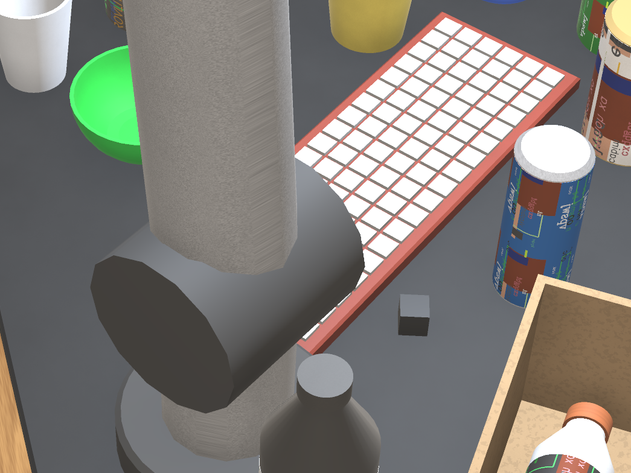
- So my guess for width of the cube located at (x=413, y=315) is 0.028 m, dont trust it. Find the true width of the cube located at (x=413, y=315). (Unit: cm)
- 2.1 cm
